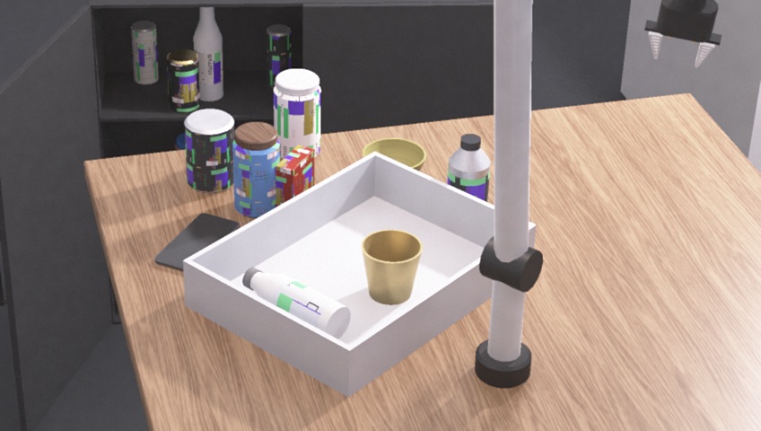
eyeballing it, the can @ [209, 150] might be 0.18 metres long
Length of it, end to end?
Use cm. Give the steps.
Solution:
Distance ≈ 262.3 cm
Edges: (209, 109), (209, 192)
Apparent size = 192 − 109 = 83 px
Focal length ≈ 1730 px
Physical size = distance × apparent size ÷ focal length = 262.3 × 83 ÷ 1730 = 12.6 cm
